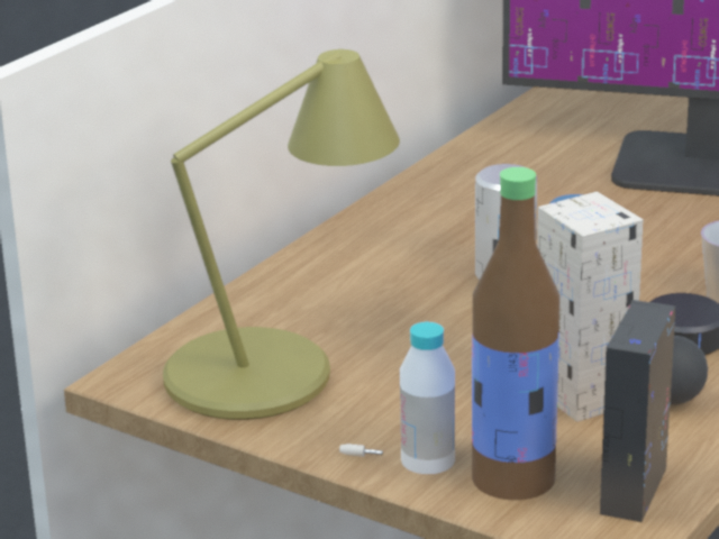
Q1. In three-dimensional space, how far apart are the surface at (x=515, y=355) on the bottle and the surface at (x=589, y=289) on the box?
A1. 0.16 m.

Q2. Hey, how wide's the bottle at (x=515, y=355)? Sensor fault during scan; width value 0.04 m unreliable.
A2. 0.07 m.

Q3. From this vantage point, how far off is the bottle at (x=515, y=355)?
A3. 1.64 m.

